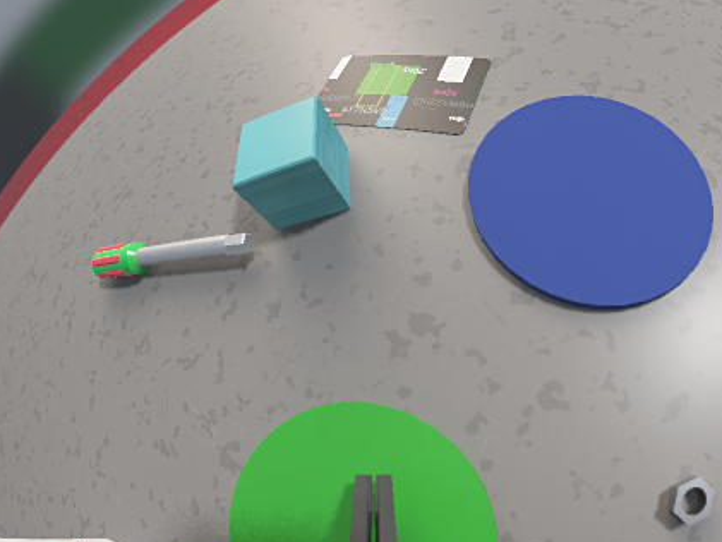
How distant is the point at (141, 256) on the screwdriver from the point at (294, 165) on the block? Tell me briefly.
Roughly 10.3 cm in a straight line.
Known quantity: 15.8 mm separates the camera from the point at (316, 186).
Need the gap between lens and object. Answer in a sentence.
That 15.8 mm doesn't fit this picture. I'd estimate 15.8 cm.
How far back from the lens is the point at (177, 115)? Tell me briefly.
27 cm, roughly.
